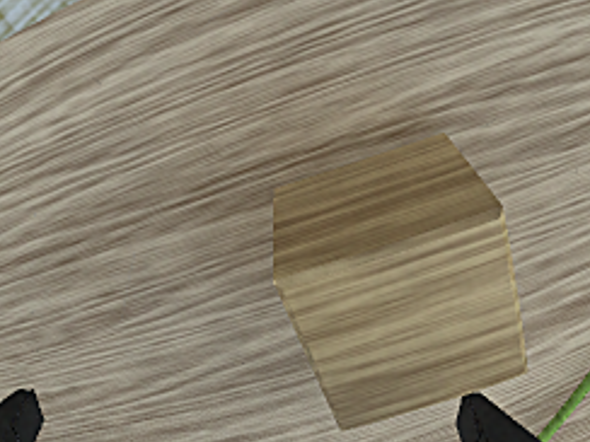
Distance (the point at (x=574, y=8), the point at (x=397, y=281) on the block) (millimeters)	80
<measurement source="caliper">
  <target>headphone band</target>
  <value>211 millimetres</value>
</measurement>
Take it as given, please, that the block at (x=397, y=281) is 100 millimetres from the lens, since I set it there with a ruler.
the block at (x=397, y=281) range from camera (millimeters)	100
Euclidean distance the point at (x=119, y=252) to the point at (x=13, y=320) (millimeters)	44
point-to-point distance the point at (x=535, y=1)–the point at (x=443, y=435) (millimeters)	137
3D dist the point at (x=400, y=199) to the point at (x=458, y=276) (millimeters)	20
